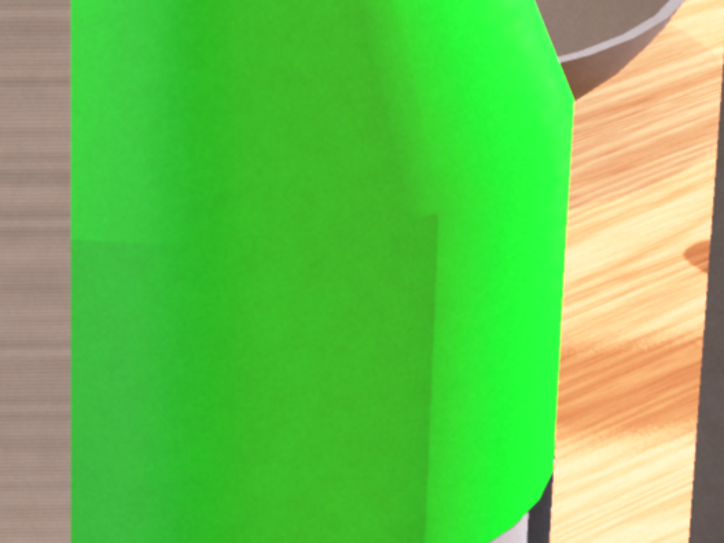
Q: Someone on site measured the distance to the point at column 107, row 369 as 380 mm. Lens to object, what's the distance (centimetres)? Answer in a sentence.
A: The z-distance from the camera to the point at column 107, row 369 is 38 cm.
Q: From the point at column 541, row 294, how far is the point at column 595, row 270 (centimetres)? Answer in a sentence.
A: The straight-line distance between the point at column 541, row 294 and the point at column 595, row 270 is 51.9 cm.
